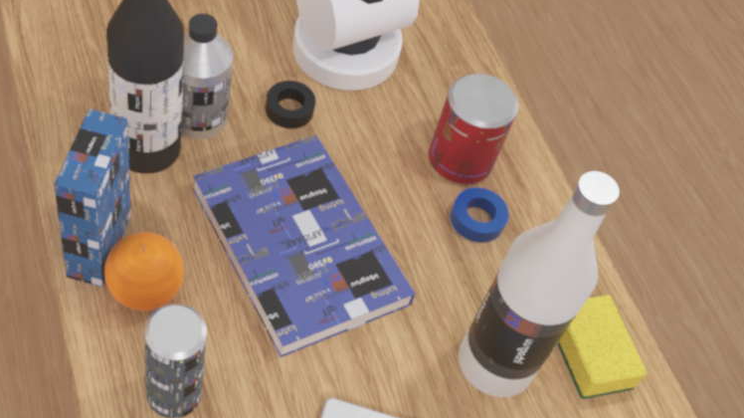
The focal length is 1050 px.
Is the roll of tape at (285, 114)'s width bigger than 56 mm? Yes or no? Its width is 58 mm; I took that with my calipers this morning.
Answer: yes
